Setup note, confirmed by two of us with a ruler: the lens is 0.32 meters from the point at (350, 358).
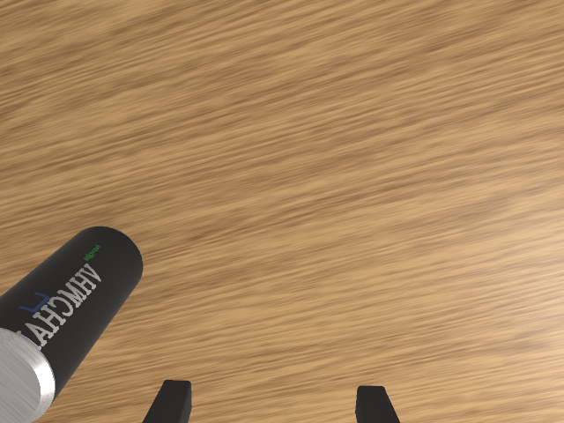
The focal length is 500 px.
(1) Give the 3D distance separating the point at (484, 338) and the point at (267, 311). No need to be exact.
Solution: around 0.14 meters
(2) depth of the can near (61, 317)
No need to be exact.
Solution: around 0.21 meters
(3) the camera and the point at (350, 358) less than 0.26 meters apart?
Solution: no
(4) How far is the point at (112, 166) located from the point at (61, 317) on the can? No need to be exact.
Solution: around 0.1 meters
